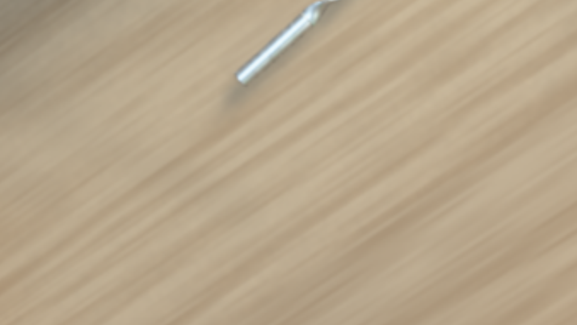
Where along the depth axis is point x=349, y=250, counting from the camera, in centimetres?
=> 17.3 centimetres.
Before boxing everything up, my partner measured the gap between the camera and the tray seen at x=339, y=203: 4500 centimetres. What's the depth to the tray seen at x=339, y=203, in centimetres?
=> I think there's been a mix-up: it looks like 17.5 centimetres, not 4500 centimetres.
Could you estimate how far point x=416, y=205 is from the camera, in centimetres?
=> 17 centimetres.
